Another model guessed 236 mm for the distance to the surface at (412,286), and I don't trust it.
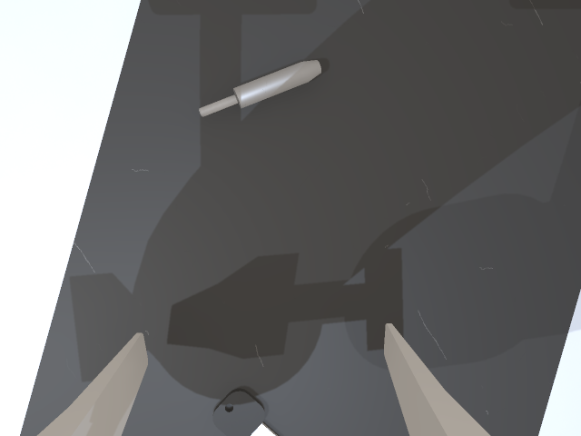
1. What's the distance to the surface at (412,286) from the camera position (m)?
0.195 metres
